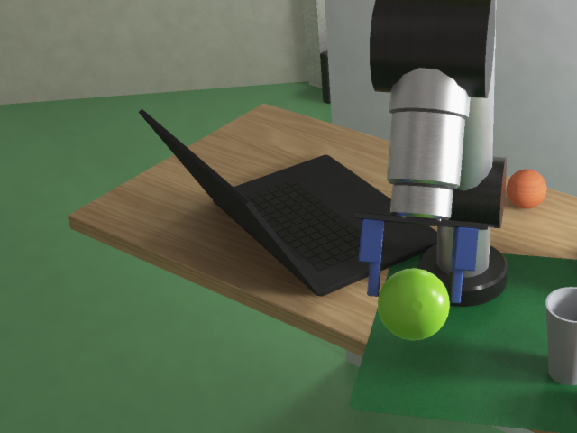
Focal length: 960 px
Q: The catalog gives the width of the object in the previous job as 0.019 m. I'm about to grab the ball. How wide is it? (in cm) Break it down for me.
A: Distance ≈ 159.0 cm
Opposite edges: (512, 202), (540, 175)
Size in the image = √((540 − 512)² + (202 − 175)²) = 39 px
Physical size = distance × size in the image / focal length = 159.0 × 39 / 960 = 6.5 cm
